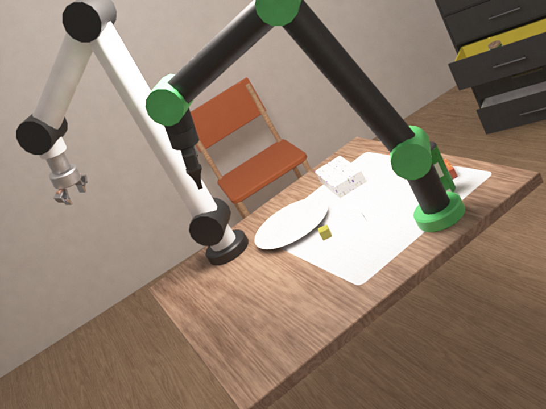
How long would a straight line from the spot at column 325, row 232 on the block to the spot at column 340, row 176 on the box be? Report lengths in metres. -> 0.25 m
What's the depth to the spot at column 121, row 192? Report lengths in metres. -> 3.9 m
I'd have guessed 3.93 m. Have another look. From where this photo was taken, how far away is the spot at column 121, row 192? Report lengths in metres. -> 3.9 m
